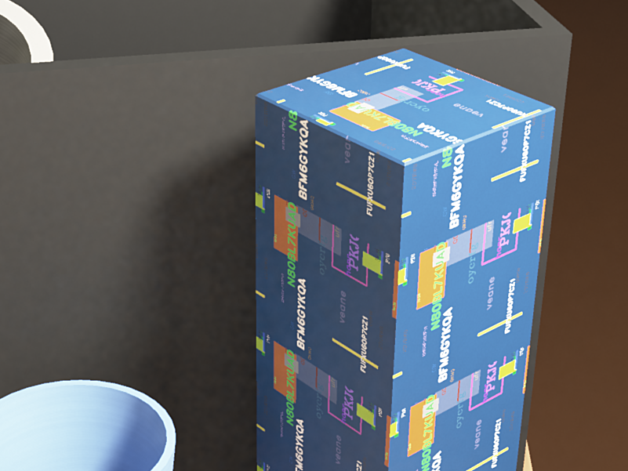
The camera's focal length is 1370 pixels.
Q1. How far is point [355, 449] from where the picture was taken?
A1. 19 inches

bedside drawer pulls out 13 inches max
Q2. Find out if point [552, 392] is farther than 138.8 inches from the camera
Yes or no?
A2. no

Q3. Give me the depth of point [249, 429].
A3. 22.8 inches

